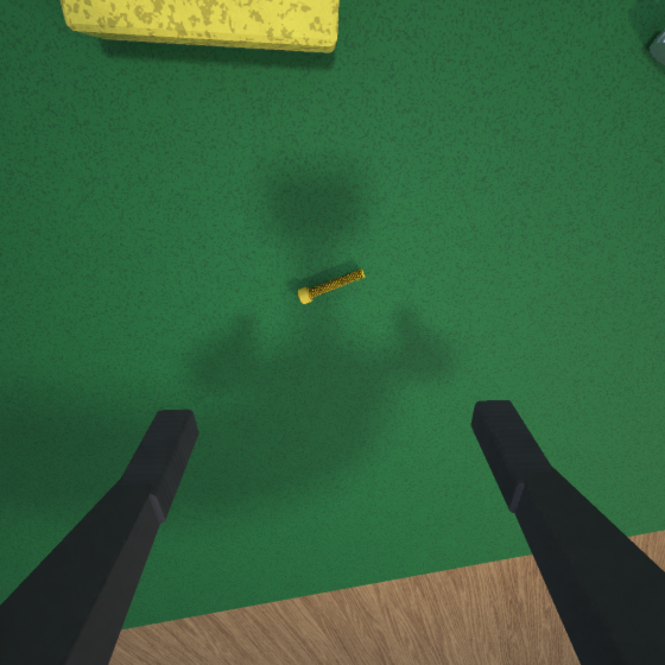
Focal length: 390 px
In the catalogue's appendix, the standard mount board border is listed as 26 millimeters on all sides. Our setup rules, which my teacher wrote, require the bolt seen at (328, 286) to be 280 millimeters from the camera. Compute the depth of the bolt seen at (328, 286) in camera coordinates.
Roughly 225 millimeters.
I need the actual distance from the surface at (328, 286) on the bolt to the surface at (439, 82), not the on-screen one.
Roughly 113 millimeters.
